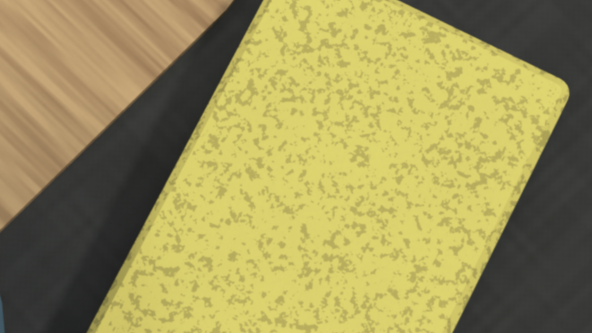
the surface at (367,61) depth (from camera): 55.8 centimetres
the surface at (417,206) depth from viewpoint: 55 centimetres
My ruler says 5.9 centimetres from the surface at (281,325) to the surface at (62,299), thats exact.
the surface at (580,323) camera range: 57.1 centimetres
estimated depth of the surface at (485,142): 55.2 centimetres
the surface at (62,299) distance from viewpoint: 57.1 centimetres
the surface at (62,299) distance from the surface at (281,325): 5.9 centimetres
